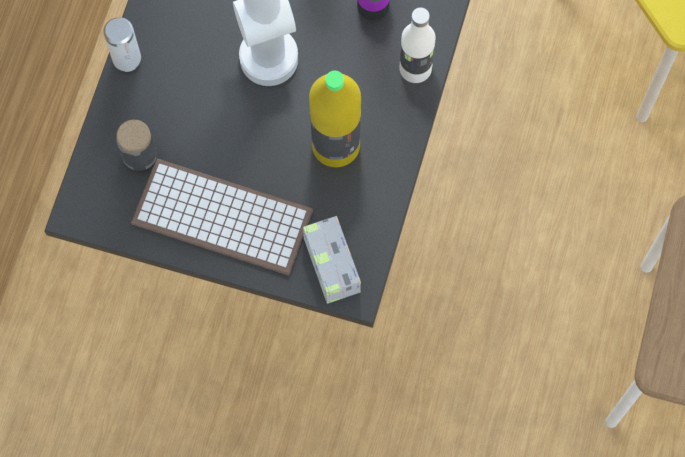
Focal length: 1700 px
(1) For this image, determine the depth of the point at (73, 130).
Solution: about 409cm
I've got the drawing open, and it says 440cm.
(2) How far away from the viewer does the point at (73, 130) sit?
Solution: 440cm
